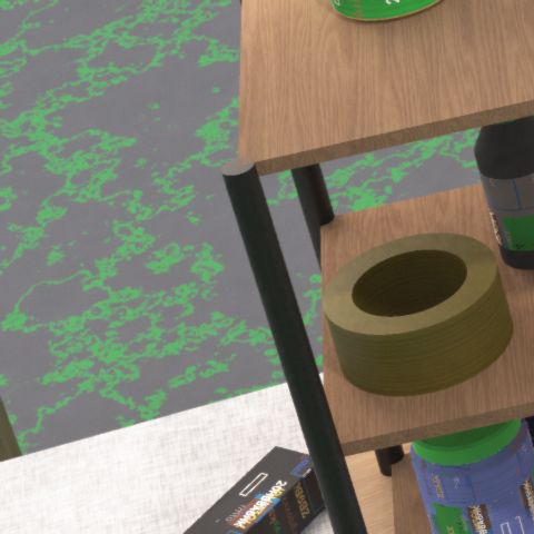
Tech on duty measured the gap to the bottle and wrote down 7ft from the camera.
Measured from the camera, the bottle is 7ft away.
